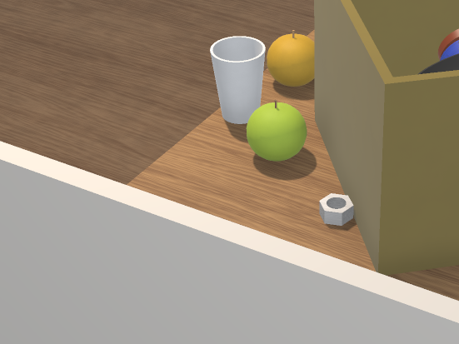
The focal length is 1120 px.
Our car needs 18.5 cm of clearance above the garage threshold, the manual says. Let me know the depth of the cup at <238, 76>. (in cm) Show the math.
Physical size ≈ 10.5 cm
Opposite edges: (237, 36), (237, 123)
Size in pixels = 123 - 36 = 87 px
Depth = focal length × physical size / size in pixels = 1120 × 10.5 / 87 = 135.2 cm
